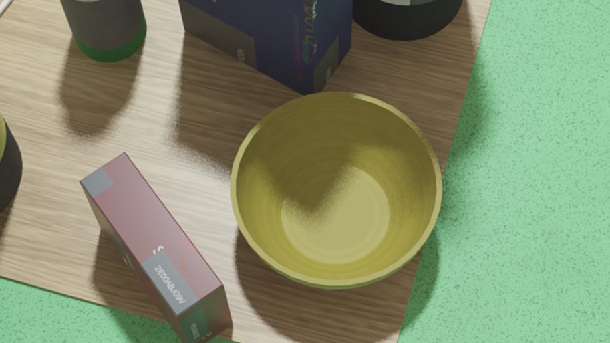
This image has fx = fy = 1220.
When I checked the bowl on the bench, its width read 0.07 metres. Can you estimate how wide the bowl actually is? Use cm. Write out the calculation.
Real size = 7.0 cm (given)
There's nothing to calculate: the width is 7.0 cm.
